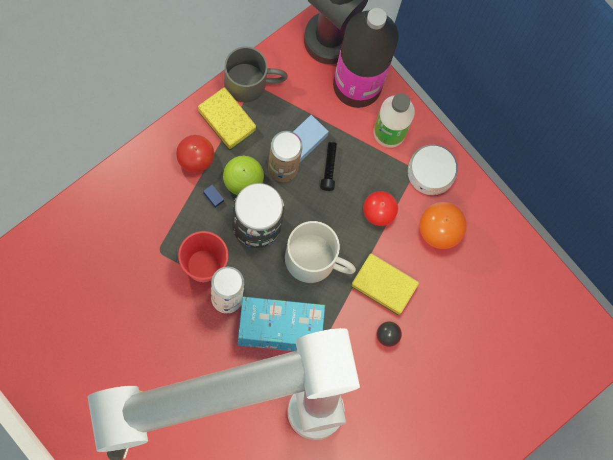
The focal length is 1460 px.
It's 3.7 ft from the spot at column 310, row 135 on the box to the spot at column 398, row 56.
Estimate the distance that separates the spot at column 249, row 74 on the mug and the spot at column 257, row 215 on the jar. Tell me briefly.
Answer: It comes to 1.3 ft.
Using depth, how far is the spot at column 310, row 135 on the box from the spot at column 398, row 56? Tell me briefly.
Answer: I'll go with the given 3.7 ft.
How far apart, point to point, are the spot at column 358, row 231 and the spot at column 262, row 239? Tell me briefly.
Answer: 0.8 ft
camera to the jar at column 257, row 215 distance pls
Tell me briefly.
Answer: Depth: 10.2 ft.
